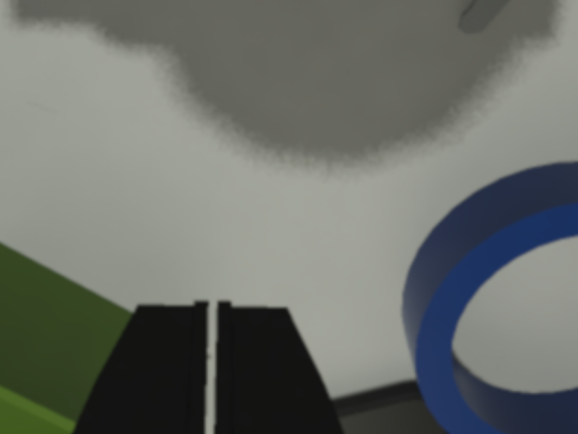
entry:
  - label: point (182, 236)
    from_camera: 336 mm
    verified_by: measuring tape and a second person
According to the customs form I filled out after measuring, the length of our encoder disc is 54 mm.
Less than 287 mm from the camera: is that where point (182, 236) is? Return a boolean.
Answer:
False
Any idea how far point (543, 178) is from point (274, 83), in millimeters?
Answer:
Approx. 104 mm.
